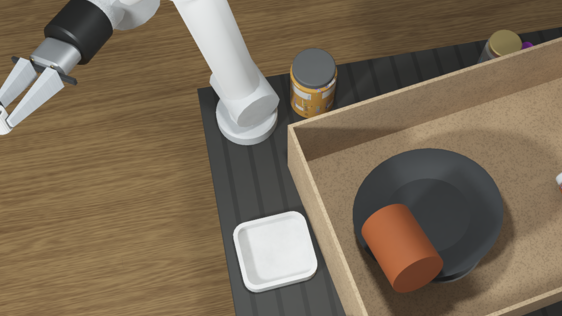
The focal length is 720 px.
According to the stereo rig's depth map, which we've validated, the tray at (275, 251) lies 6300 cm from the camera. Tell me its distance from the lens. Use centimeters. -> That 6300 cm doesn't fit this picture. I'd estimate 126.4 cm.
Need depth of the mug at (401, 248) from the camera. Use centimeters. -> 105.1 cm
